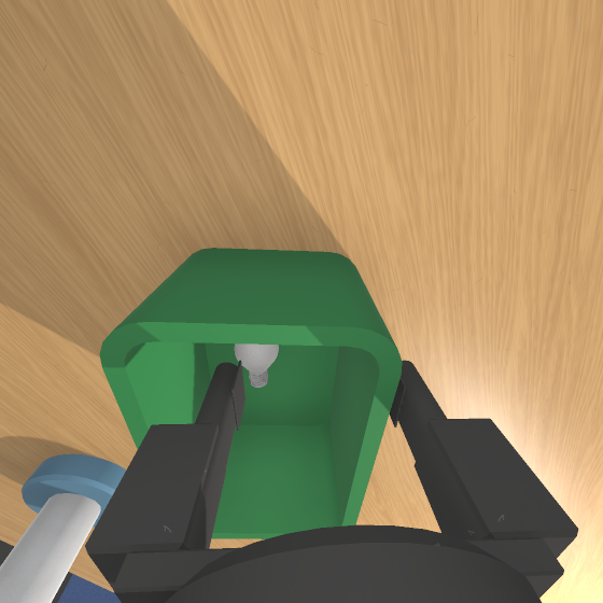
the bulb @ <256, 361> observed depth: 15cm
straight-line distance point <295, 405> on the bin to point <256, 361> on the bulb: 8cm
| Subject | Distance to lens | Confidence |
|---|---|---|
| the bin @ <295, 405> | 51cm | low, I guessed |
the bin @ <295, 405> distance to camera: 20cm
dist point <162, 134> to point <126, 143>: 2cm
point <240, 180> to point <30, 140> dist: 9cm
